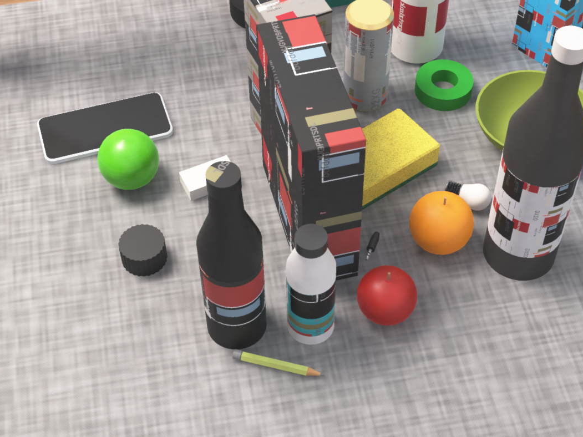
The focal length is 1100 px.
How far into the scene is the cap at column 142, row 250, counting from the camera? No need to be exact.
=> 113 cm.
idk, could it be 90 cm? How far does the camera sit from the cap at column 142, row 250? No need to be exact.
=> 113 cm.
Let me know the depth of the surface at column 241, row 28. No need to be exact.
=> 138 cm.
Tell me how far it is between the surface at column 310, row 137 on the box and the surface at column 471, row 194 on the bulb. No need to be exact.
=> 27 cm.
